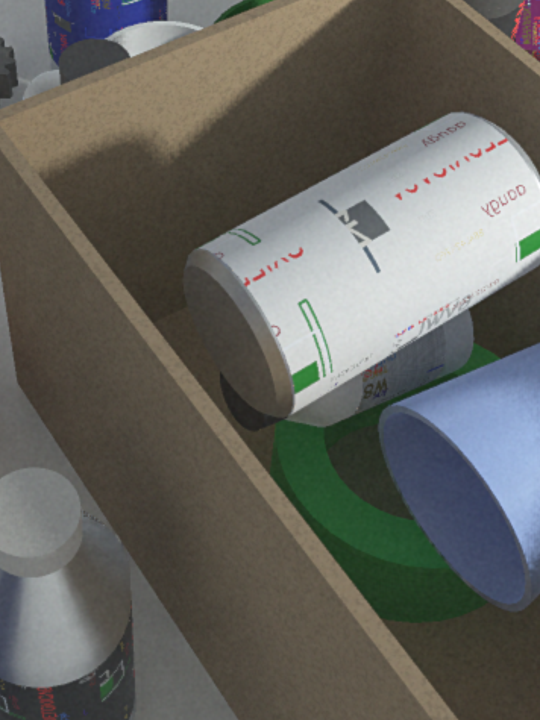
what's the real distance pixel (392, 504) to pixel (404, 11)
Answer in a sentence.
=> As the crow flies, pixel (392, 504) to pixel (404, 11) is 214 mm.
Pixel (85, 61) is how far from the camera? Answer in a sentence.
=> Measured from the camera, pixel (85, 61) is 504 mm away.
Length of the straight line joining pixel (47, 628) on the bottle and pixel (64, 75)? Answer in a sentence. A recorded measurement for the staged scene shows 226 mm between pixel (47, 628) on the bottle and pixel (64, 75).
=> Measured point to point, pixel (47, 628) on the bottle and pixel (64, 75) are 226 mm apart.
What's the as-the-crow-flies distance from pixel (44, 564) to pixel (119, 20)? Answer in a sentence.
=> The segment joining pixel (44, 564) and pixel (119, 20) has a length of 373 mm.
